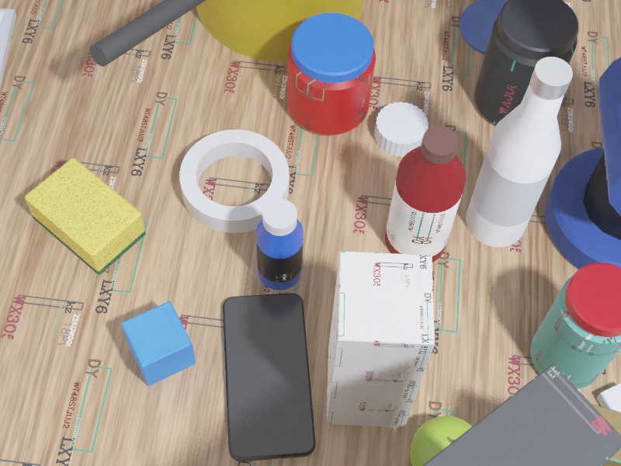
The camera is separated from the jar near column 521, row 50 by 90.4 cm.
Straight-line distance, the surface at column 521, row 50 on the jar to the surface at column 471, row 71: 14.2 cm.
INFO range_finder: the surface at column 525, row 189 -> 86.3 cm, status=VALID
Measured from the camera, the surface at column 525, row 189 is 86.3 cm away.
